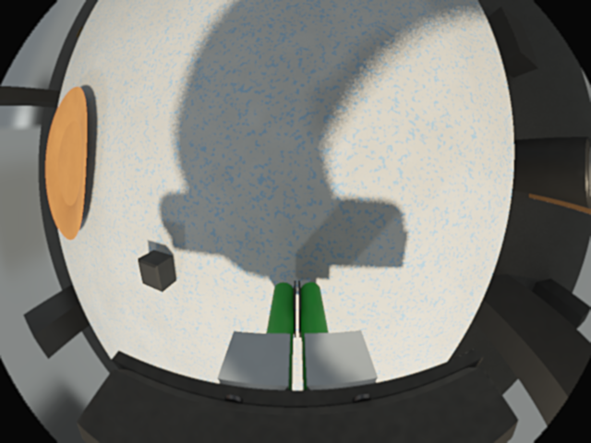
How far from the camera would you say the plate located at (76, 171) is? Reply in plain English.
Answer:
The plate located at (76, 171) has a depth from the camera of 11.5 centimeters.
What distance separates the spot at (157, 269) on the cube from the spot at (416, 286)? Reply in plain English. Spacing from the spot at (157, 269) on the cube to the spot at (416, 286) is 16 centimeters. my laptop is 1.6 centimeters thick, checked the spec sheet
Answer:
The 3D distance between the spot at (157, 269) on the cube and the spot at (416, 286) comes to 16 centimeters.
